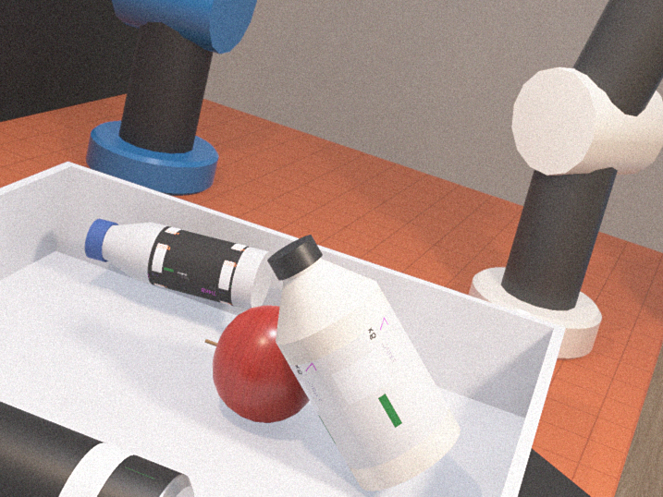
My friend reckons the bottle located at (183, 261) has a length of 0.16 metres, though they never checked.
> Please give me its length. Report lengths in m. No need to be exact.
About 0.14 metres.
